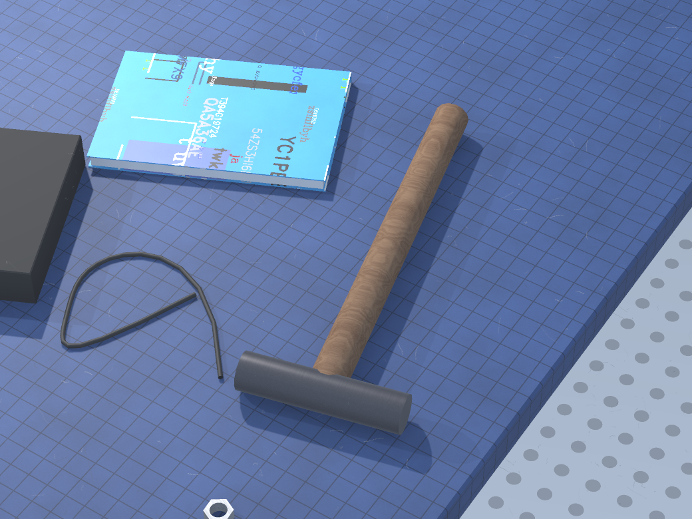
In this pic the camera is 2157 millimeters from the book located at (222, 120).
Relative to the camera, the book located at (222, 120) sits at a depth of 2157 millimeters.
